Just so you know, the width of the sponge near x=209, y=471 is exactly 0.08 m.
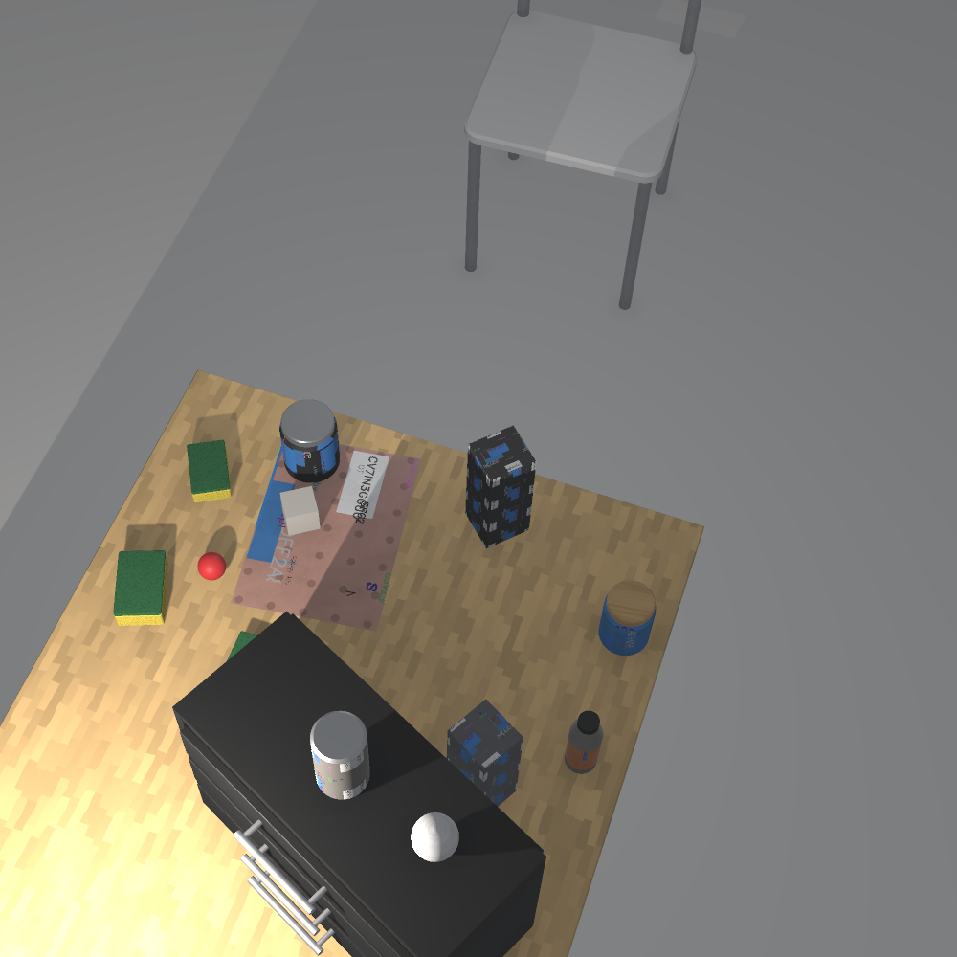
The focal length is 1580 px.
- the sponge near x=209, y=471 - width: 0.08 m
